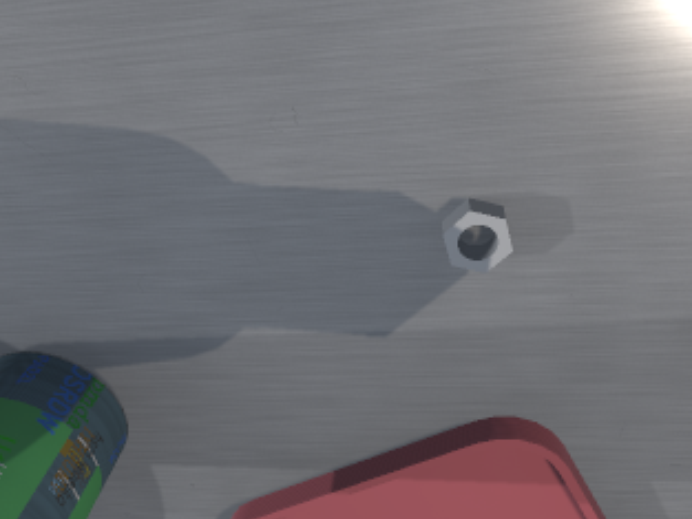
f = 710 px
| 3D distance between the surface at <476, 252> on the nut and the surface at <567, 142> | 35 millimetres |
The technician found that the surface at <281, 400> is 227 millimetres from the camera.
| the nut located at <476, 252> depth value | 190 millimetres |
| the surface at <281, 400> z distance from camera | 227 millimetres |
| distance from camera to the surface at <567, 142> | 178 millimetres |
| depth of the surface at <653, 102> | 172 millimetres |
